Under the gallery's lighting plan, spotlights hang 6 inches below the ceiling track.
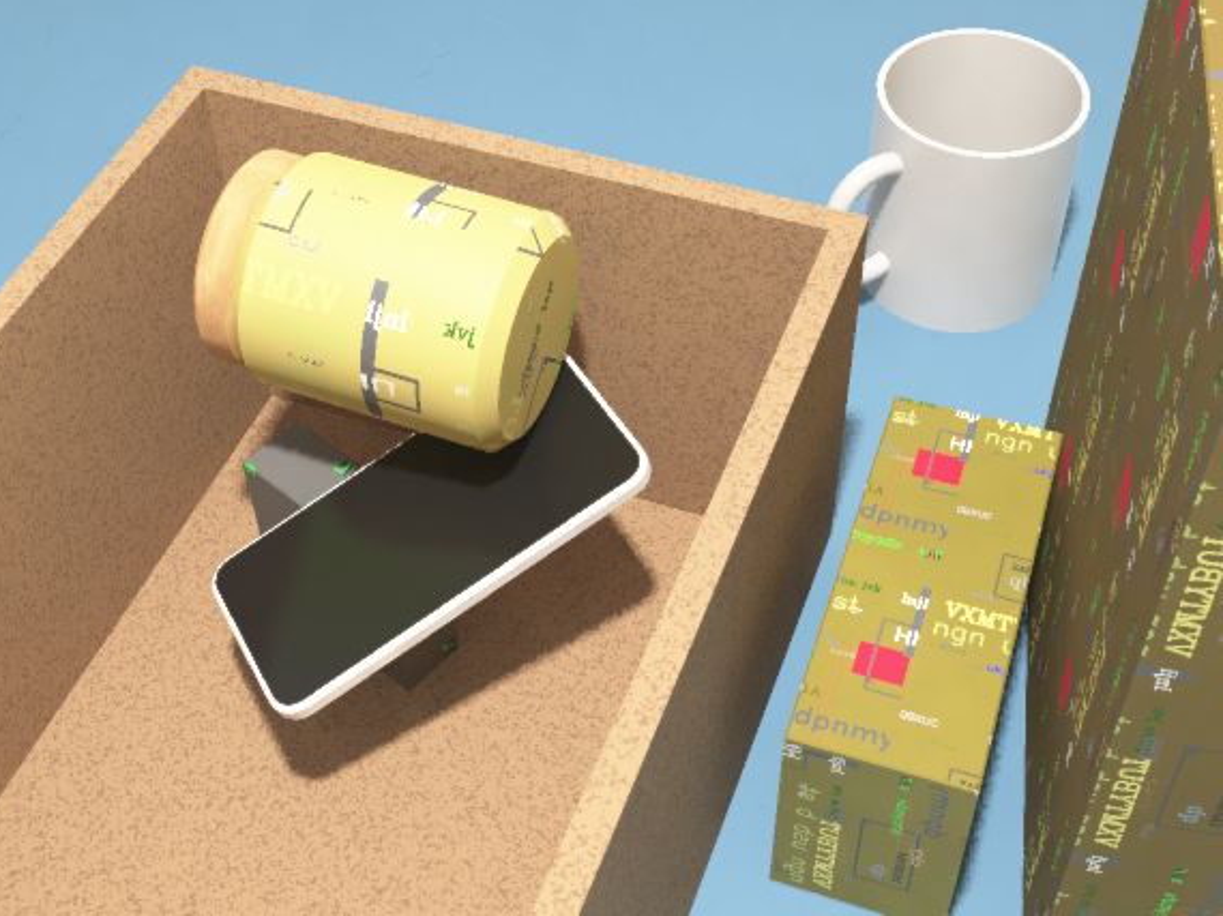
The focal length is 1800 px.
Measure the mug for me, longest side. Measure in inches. approx. 5.2 inches
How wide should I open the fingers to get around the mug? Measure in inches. approx. 3.5 inches
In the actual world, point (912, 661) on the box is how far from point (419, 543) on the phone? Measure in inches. approx. 6.7 inches
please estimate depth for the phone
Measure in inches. approx. 24.3 inches
